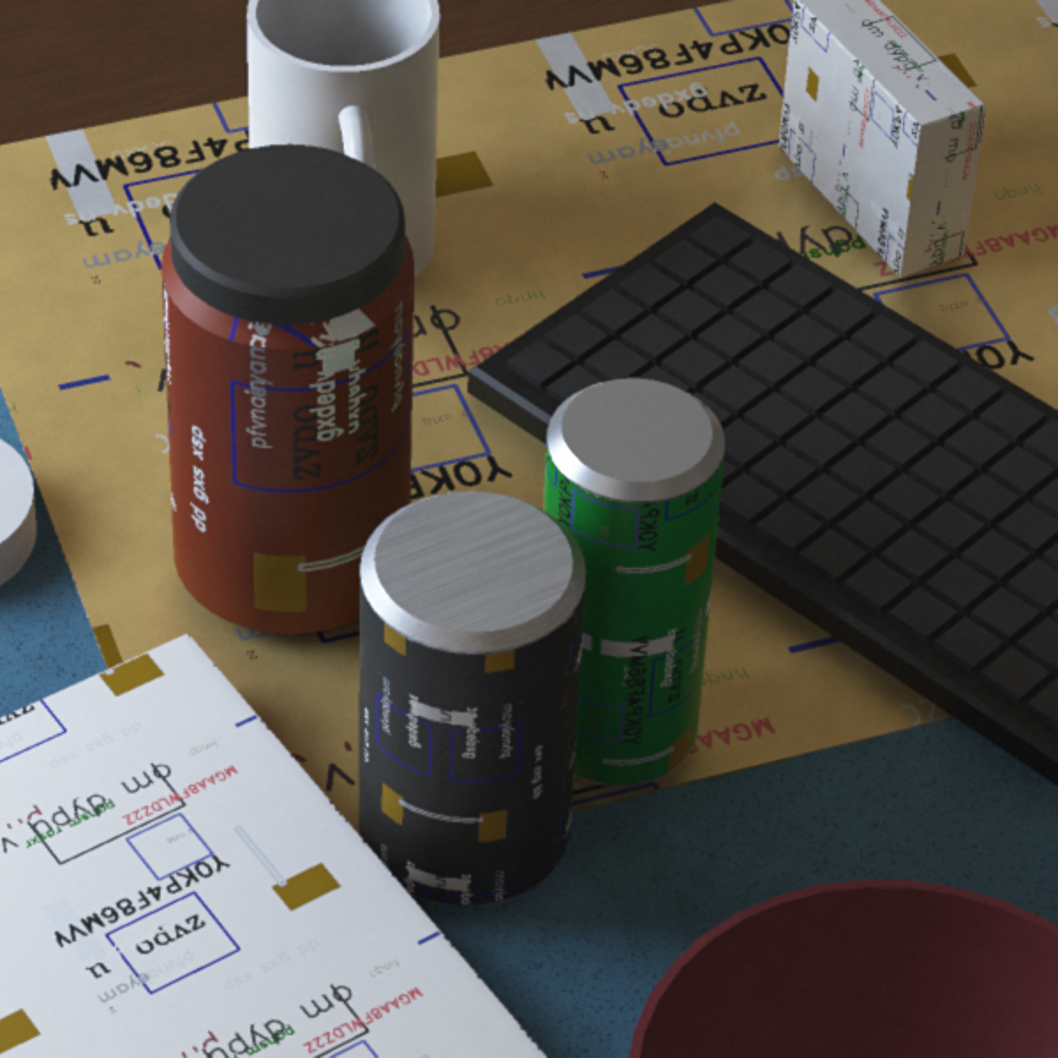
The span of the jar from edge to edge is 3 in.
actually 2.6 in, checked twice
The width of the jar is 2.6 in.
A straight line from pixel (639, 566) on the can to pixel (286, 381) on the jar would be 4.2 in long.
